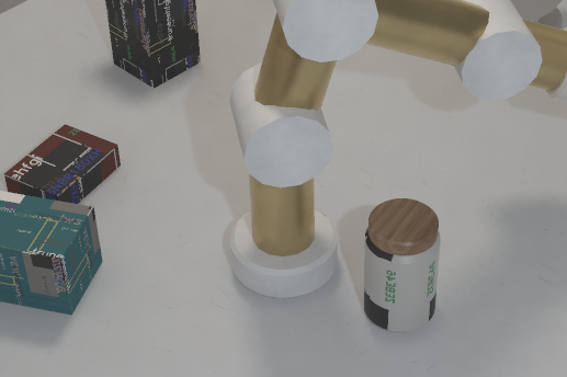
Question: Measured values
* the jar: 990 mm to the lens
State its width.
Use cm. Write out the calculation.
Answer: Distance ≈ 99.0 cm (given)
Endpoints: (364, 262), (438, 267)
Span in pixels = sqrt((438 - 364)^2 + (267 - 262)^2) = 74 px
Focal length ≈ 1180 px
True span = distance * span in pixels / focal length = 99.0 * 74 / 1180 = 6.2 cm
